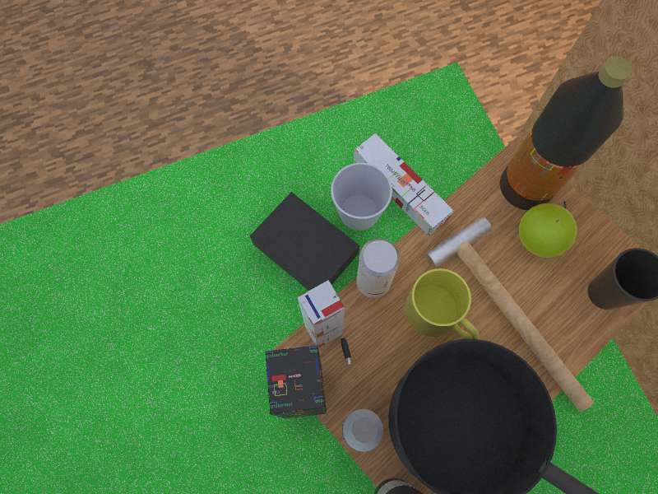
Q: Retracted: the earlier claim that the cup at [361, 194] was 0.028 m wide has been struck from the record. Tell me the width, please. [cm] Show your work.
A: Depth ≈ 85.8 cm
Edge pixels: (335, 206), (390, 183)
Apparent size = √((390 − 335)² + (206 − 183)²) = 60 px
Focal length ≈ 560 px
True size = depth × apparent size ÷ focal length = 85.8 × 60 ÷ 560 = 9.2 cm
